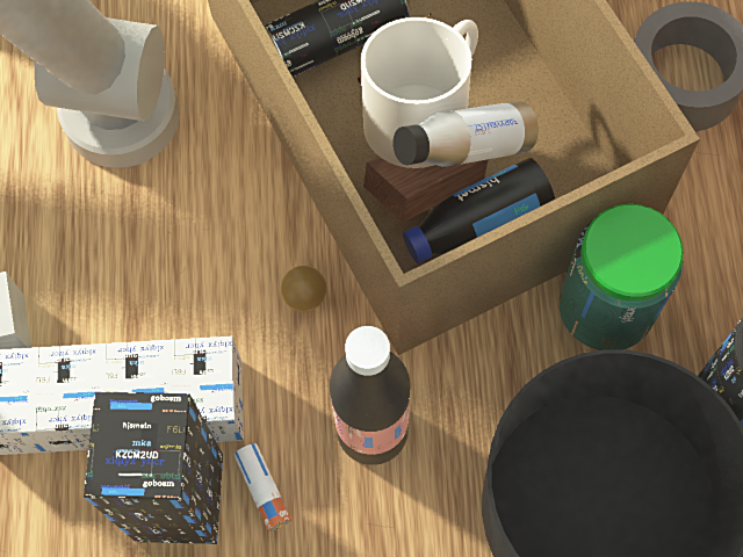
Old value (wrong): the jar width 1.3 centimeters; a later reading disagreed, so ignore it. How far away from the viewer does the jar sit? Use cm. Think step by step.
True size ≈ 8.0 cm
Opposite edges: (574, 254), (667, 300)
Size in pixels = √((667 − 574)² + (300 − 254)²) = 104 px
Focal length ≈ 1310 px
Distance from the camera = focal length × true size / size in pixels = 1310 × 8.0 / 104 = 100.8 cm
